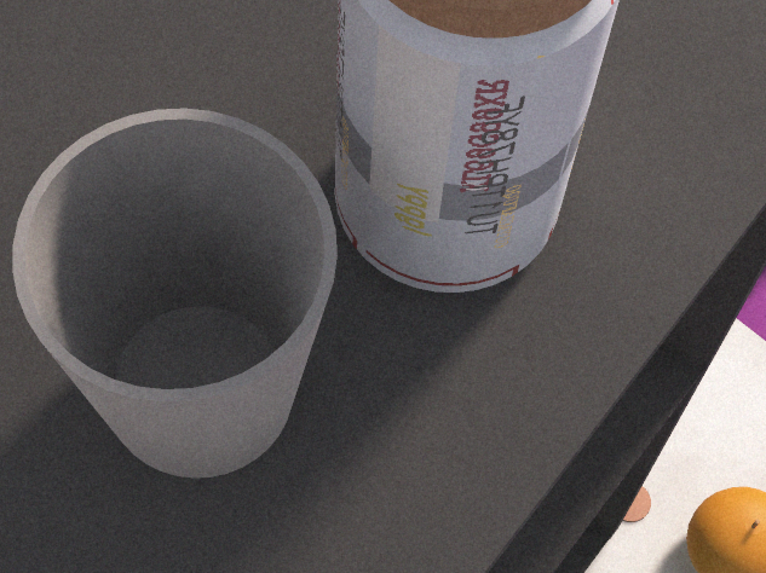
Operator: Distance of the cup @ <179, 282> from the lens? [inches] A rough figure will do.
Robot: 19 inches
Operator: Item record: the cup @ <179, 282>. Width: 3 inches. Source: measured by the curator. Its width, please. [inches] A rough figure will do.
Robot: 3 inches
